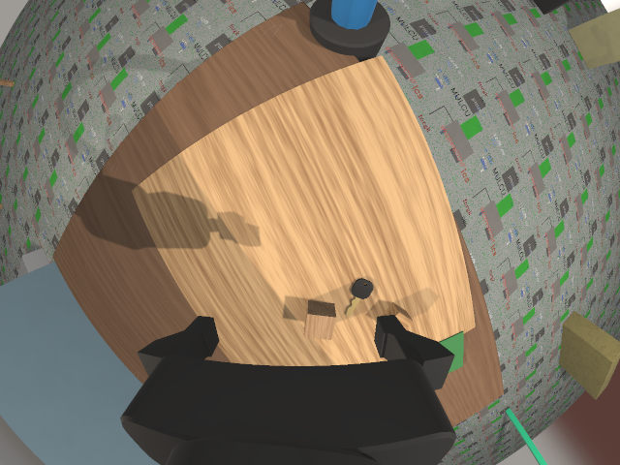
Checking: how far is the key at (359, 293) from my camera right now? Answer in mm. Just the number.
269

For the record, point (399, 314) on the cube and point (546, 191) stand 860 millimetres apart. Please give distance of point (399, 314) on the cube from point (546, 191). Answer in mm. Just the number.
860

